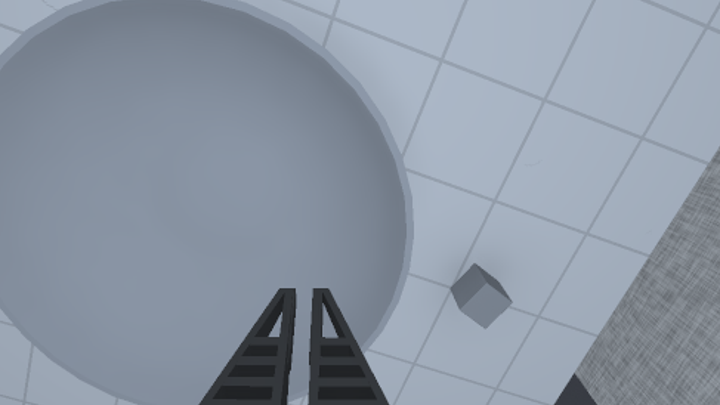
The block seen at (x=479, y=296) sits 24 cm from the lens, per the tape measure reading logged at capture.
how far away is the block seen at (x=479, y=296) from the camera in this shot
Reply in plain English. The distance from the camera to the block seen at (x=479, y=296) is 24 cm.
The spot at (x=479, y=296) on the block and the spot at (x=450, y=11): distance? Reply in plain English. The vector from the spot at (x=479, y=296) on the block to the spot at (x=450, y=11) has a length of 14 cm.
